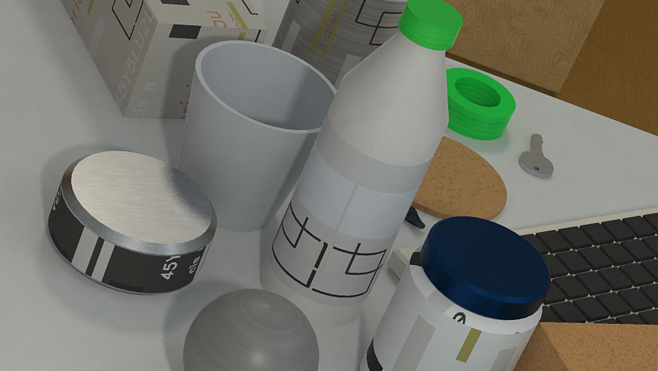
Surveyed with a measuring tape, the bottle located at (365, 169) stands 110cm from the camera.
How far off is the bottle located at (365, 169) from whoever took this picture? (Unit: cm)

110

